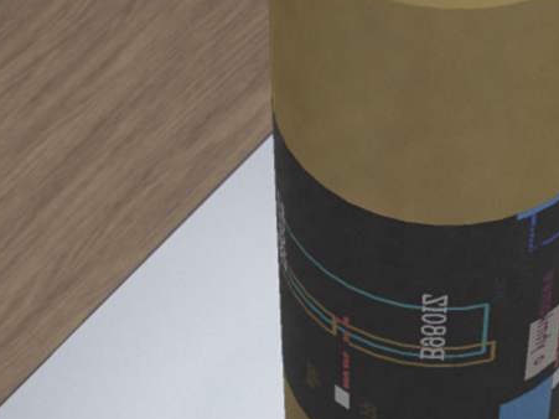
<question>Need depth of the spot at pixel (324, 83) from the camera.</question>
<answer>approximately 0.549 meters</answer>
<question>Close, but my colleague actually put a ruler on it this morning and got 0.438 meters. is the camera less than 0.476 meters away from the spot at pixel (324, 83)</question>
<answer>yes</answer>
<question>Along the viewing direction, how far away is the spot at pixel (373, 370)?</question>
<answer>approximately 0.501 meters</answer>
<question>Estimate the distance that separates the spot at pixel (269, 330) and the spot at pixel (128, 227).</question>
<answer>approximately 0.898 meters</answer>
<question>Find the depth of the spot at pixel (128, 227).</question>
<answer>approximately 1.485 meters</answer>
